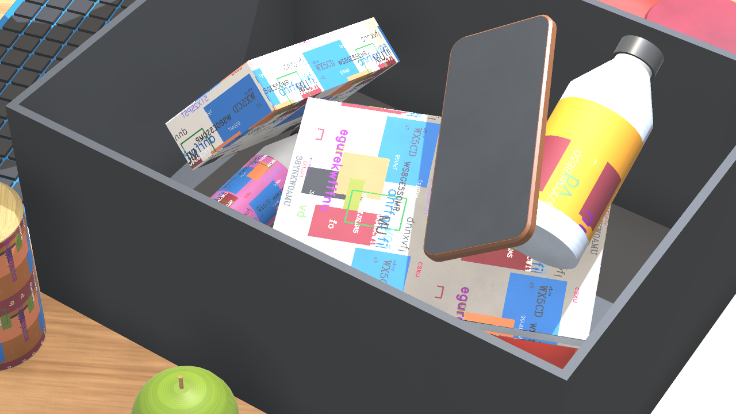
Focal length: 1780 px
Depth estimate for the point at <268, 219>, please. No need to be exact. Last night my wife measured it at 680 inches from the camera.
680 inches can't be right. It looks like about 49 inches.
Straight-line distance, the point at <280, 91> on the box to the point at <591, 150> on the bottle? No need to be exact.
9 inches.
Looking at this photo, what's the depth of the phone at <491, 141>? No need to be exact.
43 inches.
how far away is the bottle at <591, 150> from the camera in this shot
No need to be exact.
42 inches.
